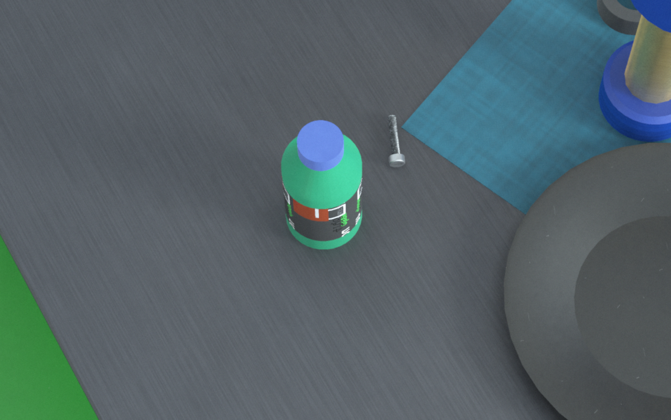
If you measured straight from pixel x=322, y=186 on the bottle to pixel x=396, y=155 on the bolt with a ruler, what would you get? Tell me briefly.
Approximately 0.111 m.
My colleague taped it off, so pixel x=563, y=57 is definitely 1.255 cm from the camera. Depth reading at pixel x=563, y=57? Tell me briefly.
1.255 cm can't be right. It looks like about 1.255 m.
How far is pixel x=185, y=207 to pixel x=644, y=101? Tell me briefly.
About 0.329 m apart.
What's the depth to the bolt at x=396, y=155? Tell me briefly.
That's 1.213 m.
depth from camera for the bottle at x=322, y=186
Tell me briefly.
Estimated at 1.117 m.
